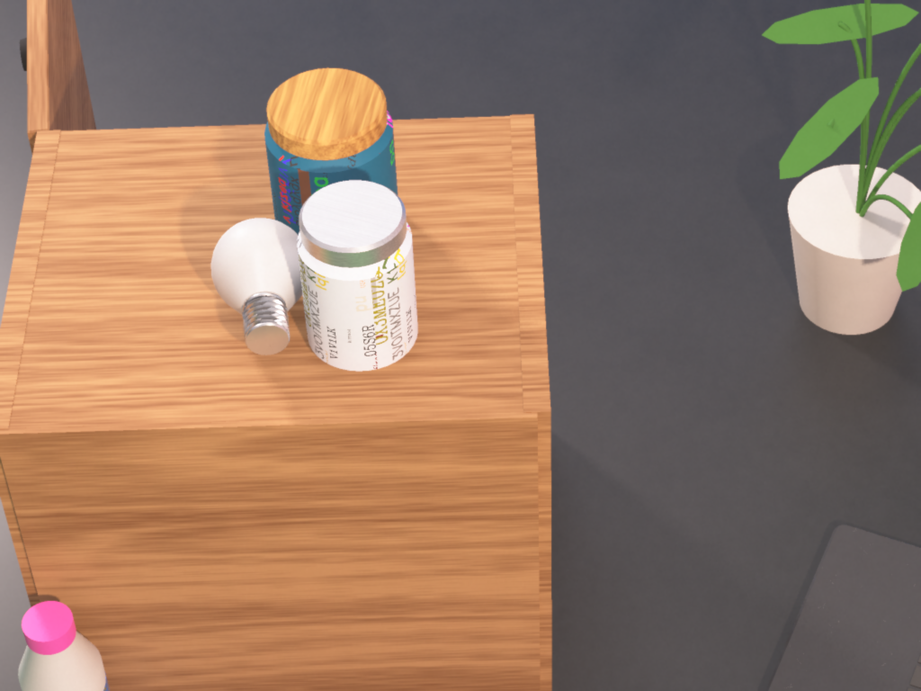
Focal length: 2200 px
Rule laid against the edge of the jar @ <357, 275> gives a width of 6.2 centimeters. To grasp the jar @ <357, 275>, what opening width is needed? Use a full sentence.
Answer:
For the jar @ <357, 275>, the width is 6.2 centimeters.
